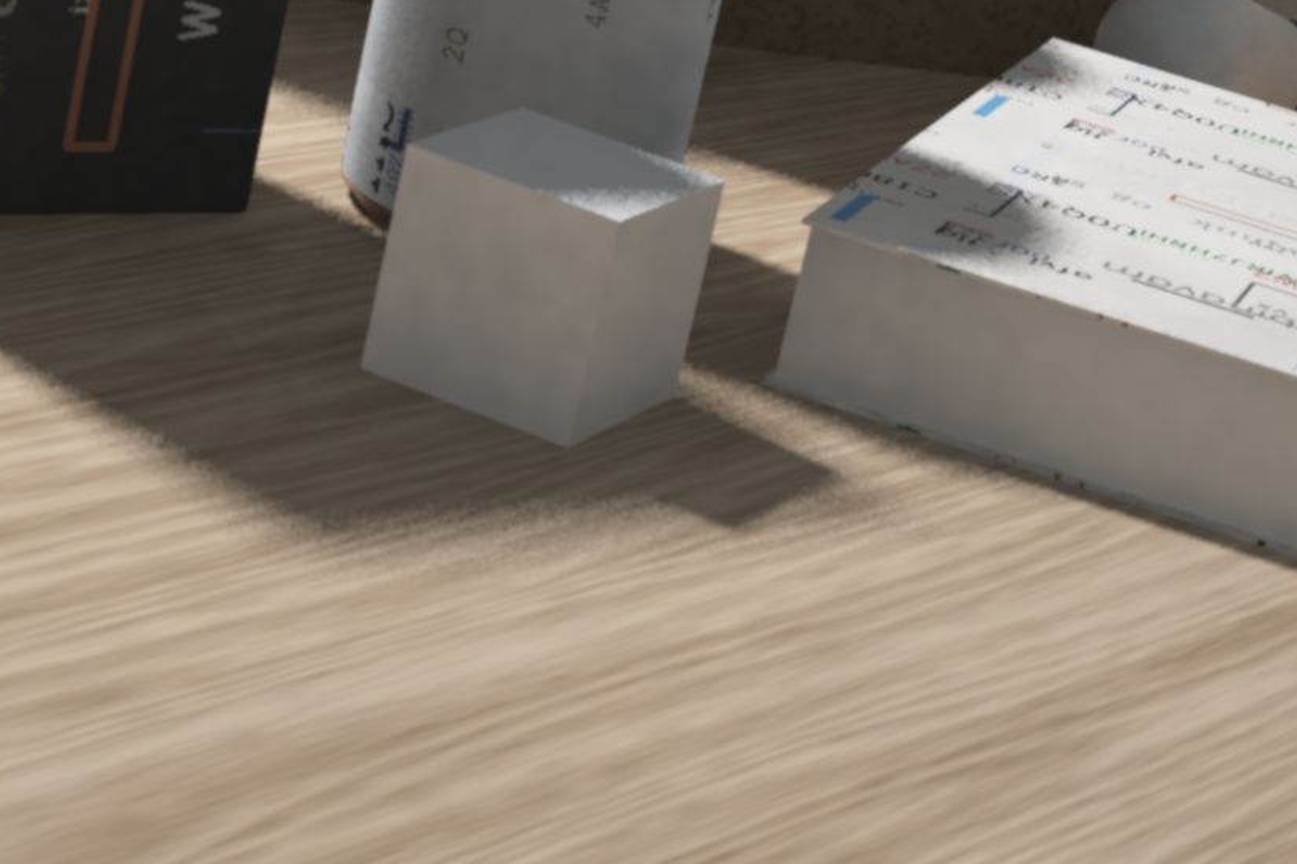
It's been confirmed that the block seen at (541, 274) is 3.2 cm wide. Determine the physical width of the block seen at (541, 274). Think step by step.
Actual size ≈ 3.2 cm, as given
There's nothing to calculate: the width is 3.2 cm.
